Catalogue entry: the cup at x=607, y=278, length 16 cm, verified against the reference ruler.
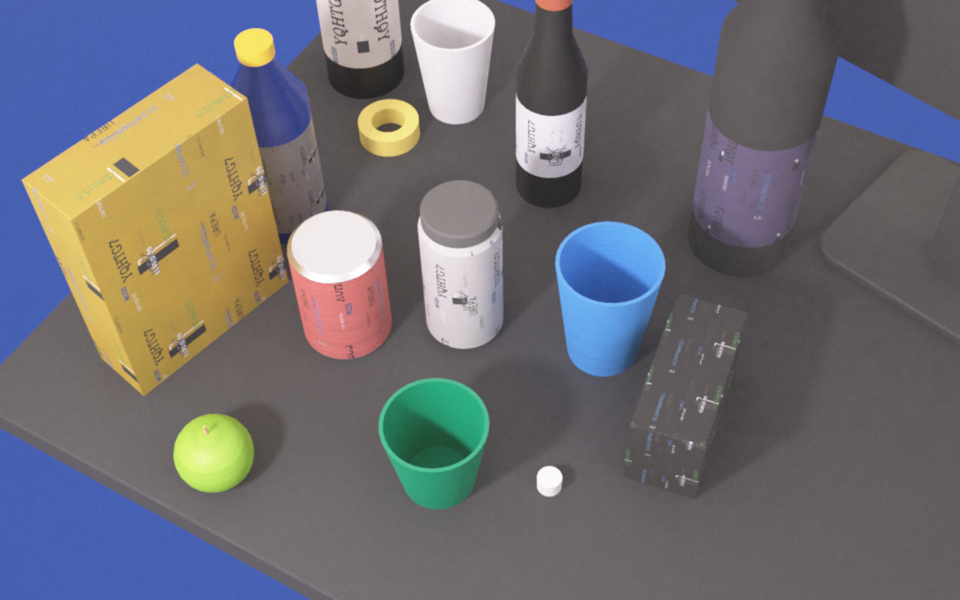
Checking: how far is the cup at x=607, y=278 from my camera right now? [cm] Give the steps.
Real size: about 16.0 cm (as stated)
Endpoints: (576, 365), (623, 223)
Size in pixels = sqrt((623 - 576)^2 + (365 - 223)^2) = 150 px
Focal length: about 1280 px
Distance from the camera = focal length * real size / size in pixels = 1280 * 16.0 / 150 = 136.5 cm
